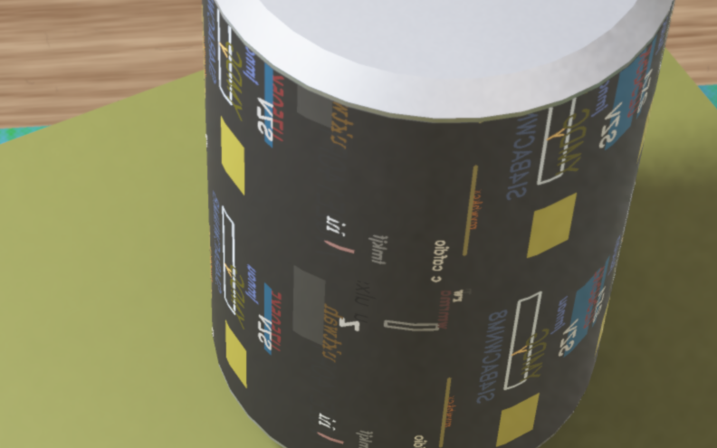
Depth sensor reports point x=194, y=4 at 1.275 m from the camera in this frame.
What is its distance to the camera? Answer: 1.275 m.
